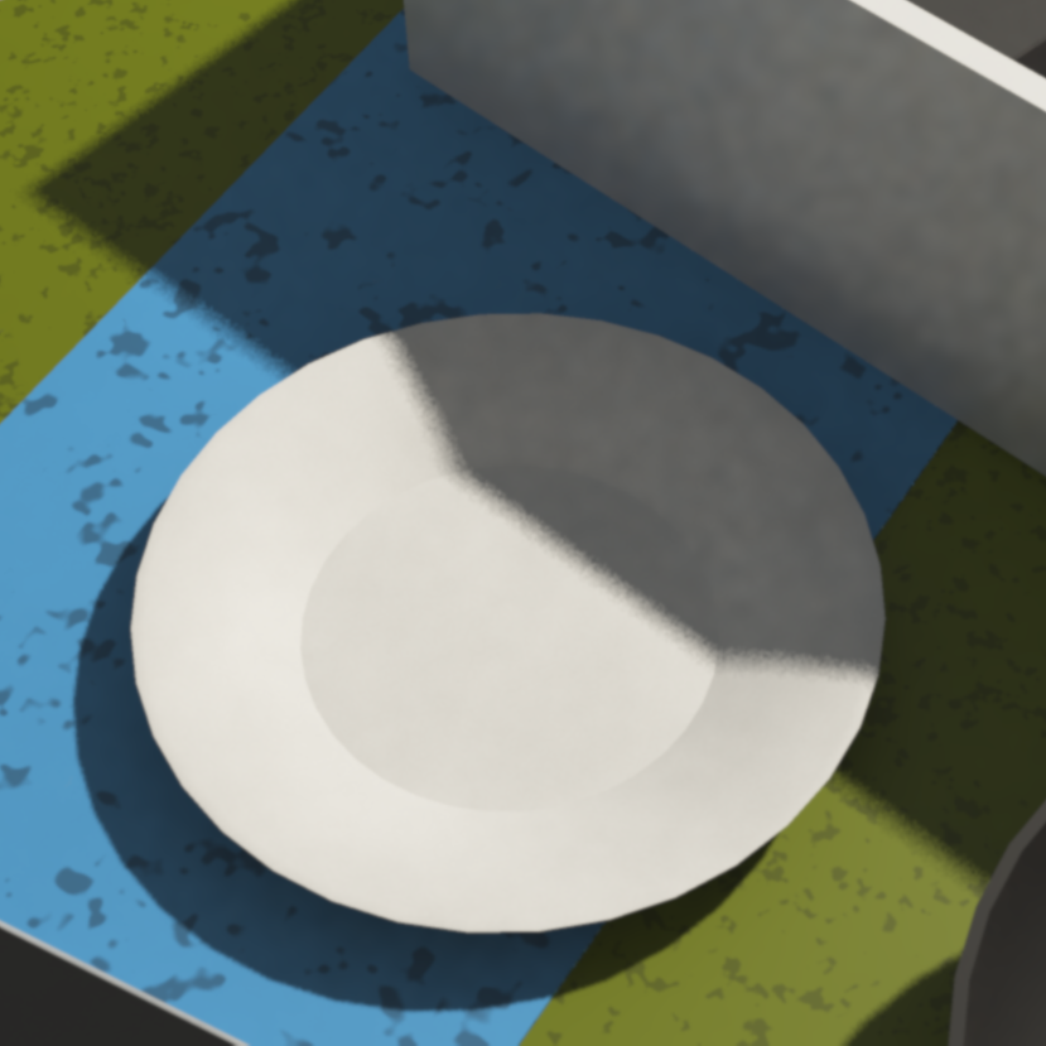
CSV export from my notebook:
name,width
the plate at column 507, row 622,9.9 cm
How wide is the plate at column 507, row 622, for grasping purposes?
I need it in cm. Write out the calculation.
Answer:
Actual size = 9.9 cm (as stated)
So the width is 9.9 cm.
